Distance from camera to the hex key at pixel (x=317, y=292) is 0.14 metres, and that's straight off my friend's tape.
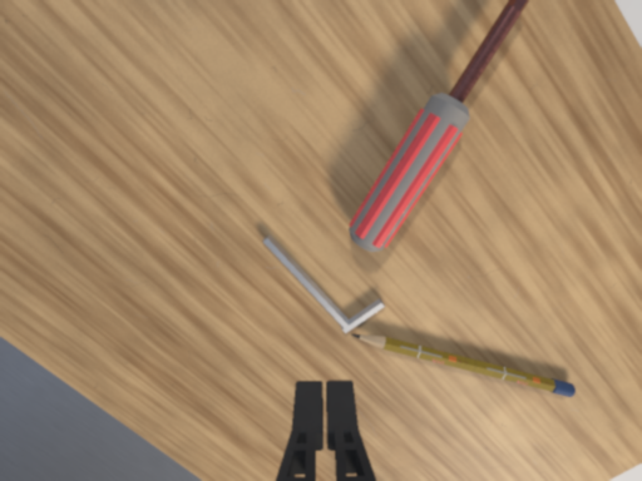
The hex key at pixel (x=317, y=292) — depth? 0.14 metres.
